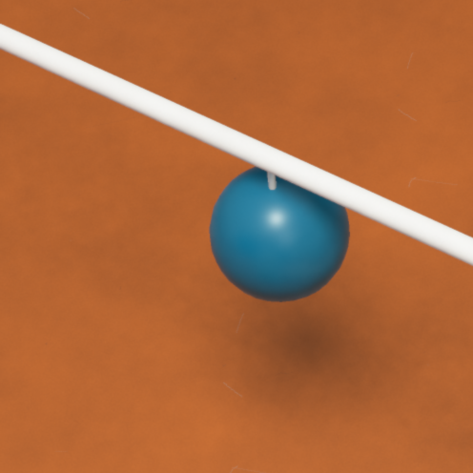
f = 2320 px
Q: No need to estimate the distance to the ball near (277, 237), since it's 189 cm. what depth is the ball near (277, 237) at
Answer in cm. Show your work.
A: Depth = 189.0 cm (as stated)
Answer: 189.0 cm
